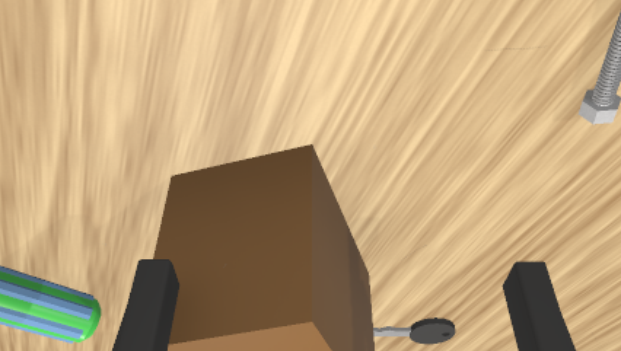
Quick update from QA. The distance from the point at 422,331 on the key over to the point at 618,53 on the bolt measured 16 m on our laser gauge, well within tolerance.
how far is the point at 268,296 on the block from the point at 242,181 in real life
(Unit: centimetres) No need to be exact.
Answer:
approximately 4 cm
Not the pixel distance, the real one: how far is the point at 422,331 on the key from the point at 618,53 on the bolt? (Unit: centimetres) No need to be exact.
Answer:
That 16 m doesn't fit this picture. I'd estimate 16 cm.
